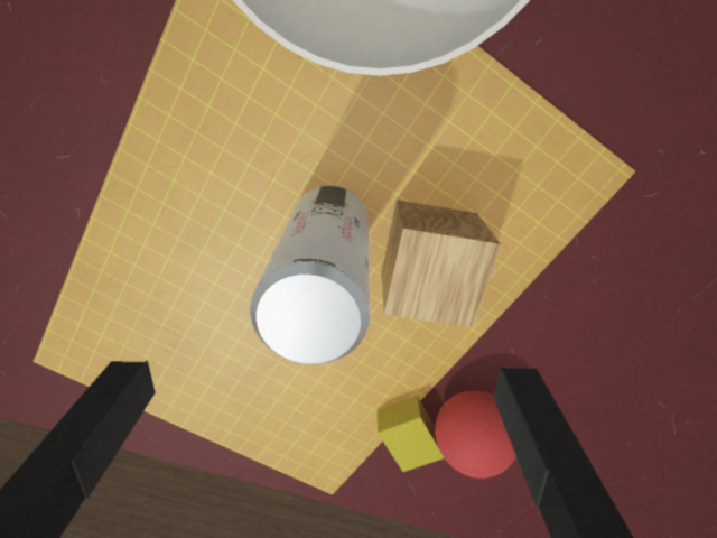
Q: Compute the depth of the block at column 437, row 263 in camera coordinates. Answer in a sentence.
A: The range from the camera to the block at column 437, row 263 is 255 mm.
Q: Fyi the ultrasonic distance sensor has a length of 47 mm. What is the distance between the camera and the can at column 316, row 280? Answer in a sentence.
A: The distance between the lens and the can at column 316, row 280 is 176 mm.
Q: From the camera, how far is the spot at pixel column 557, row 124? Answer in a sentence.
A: In camera coordinates, the spot at pixel column 557, row 124 has a depth of 276 mm.
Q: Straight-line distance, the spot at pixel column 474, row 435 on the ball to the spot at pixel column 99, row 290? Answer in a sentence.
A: As the crow flies, the spot at pixel column 474, row 435 on the ball to the spot at pixel column 99, row 290 is 310 mm.
